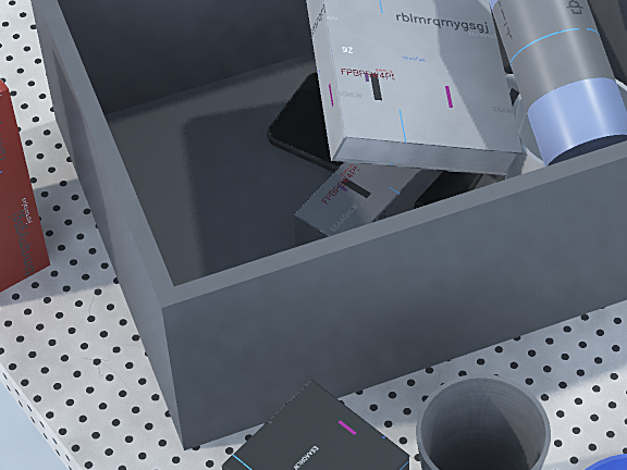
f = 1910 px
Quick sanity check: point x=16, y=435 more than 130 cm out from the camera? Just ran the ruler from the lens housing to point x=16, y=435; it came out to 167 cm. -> Yes
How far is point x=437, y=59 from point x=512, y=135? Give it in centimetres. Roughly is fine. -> 6 cm
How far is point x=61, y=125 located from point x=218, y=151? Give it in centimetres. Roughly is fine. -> 9 cm
